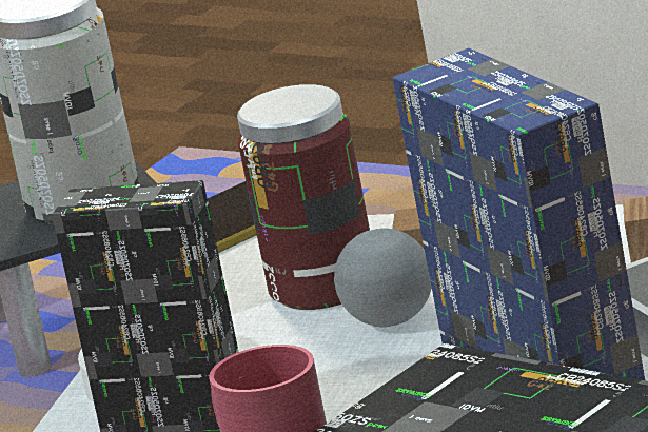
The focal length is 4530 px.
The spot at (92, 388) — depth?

~2.94 m

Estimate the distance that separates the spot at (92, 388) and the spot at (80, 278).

~0.08 m

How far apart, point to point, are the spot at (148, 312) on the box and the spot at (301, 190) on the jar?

~0.21 m

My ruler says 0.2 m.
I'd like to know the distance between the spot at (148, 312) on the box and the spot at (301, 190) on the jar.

0.2 m

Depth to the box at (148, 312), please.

~2.76 m

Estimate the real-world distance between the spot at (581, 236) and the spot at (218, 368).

~0.23 m

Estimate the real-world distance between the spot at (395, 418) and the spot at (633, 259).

~0.34 m

